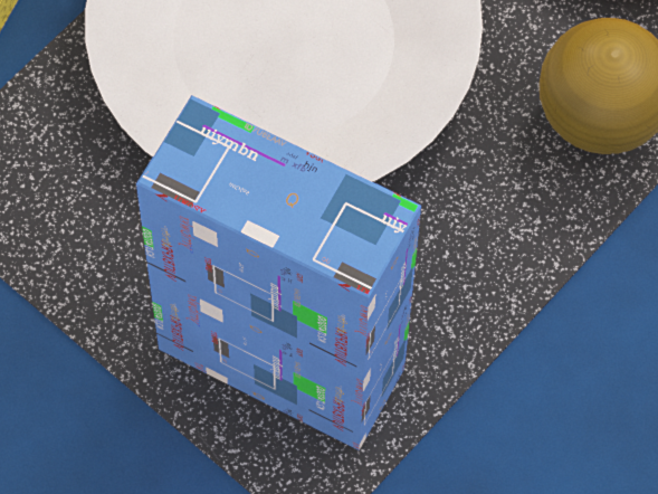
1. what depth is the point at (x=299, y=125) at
About 43.4 inches
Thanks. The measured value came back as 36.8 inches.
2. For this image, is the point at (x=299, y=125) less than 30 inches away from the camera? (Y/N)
N
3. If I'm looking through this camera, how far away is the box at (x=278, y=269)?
About 30.7 inches
